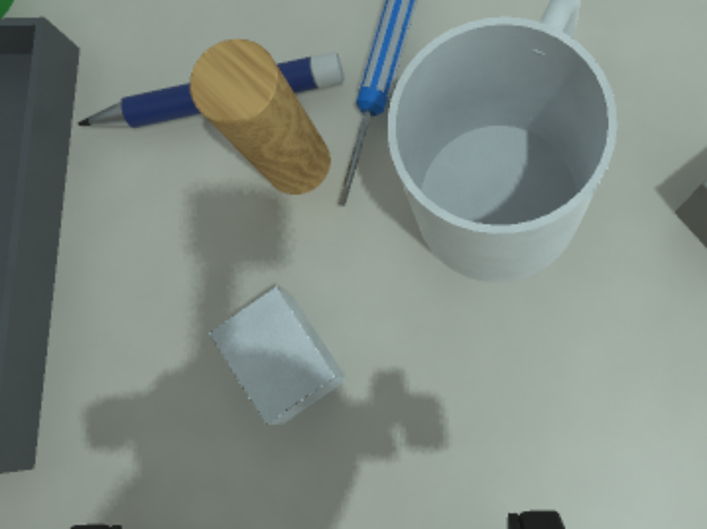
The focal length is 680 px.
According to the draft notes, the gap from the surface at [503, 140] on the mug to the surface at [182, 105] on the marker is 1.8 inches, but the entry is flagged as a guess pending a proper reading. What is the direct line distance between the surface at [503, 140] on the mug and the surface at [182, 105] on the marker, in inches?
6.4 inches

